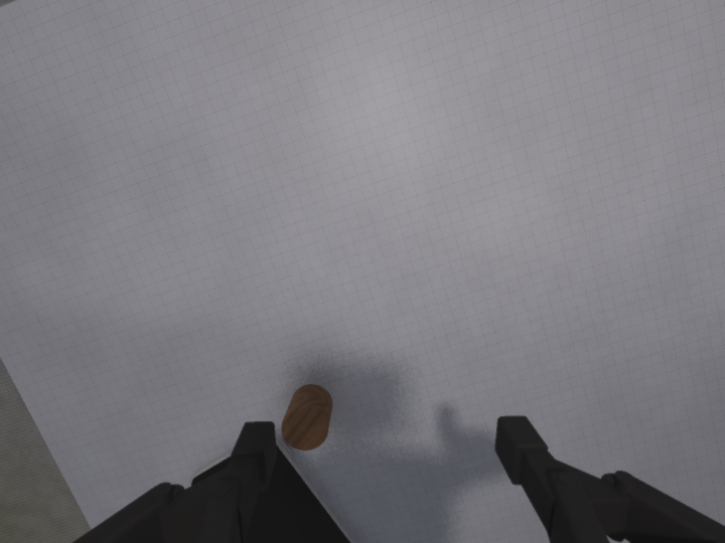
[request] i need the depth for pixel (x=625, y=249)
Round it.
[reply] 0.25m
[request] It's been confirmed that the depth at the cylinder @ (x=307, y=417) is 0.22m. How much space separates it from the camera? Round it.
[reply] 0.22m
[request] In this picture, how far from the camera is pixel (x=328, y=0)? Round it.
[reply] 0.21m
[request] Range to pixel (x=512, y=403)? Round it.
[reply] 0.25m
